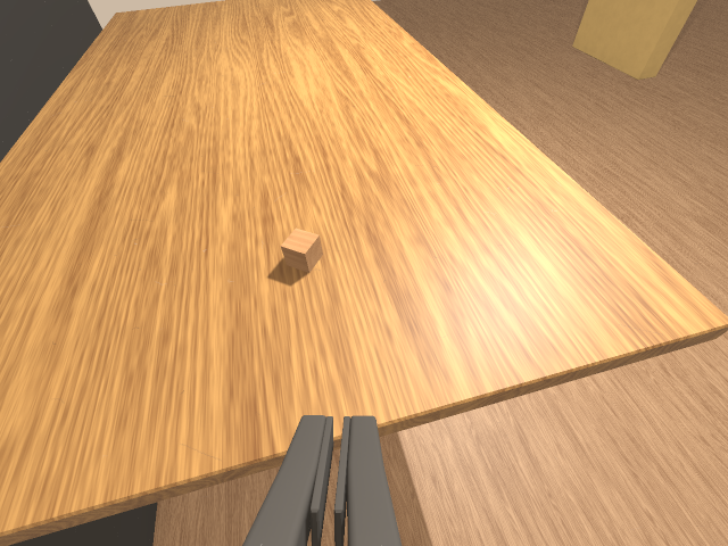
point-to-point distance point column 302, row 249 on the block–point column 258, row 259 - 6.6 centimeters
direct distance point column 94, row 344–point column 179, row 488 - 16.8 centimeters
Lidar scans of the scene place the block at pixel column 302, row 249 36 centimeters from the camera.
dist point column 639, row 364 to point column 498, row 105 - 174.6 centimeters
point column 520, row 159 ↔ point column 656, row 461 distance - 92 centimeters
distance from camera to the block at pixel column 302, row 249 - 36 centimeters
